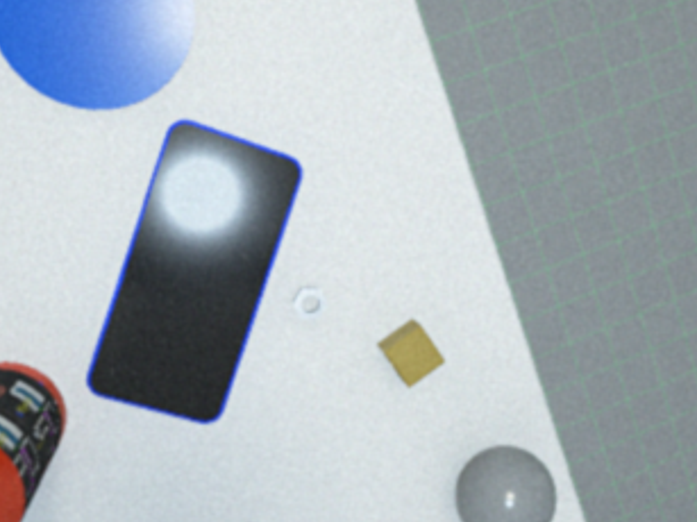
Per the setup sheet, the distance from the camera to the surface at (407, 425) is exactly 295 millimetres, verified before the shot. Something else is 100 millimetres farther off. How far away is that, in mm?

395 millimetres

